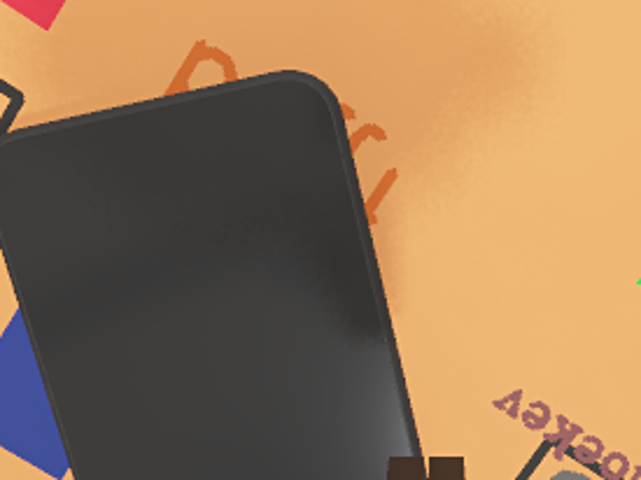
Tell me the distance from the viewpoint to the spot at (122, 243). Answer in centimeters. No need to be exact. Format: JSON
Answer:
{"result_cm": 19}
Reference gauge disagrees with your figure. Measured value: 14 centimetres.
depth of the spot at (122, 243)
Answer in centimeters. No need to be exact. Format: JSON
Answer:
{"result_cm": 14}
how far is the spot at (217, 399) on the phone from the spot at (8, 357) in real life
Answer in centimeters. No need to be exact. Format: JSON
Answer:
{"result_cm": 4}
